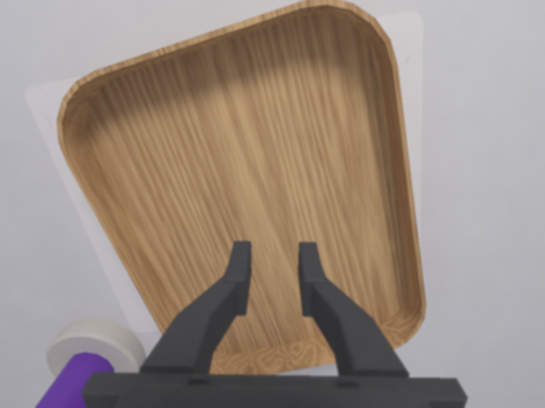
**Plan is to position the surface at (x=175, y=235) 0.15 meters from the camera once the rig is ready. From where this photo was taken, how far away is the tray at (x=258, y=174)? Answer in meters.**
0.24

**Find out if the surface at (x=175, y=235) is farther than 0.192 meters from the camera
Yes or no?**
Yes

